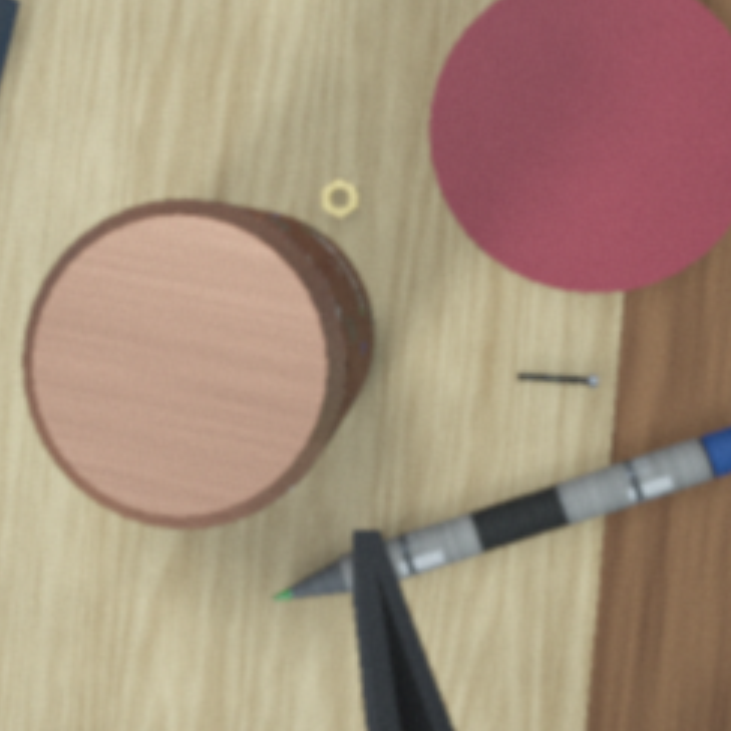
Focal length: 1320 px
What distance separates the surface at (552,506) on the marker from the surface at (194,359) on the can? 0.138 m.
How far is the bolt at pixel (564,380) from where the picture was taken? 0.393 m.
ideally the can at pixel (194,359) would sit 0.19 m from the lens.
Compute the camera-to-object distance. 0.291 m.
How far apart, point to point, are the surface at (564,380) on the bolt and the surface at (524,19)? 0.106 m.
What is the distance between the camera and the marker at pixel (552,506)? 0.387 m.
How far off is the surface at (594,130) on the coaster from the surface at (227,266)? 0.144 m.
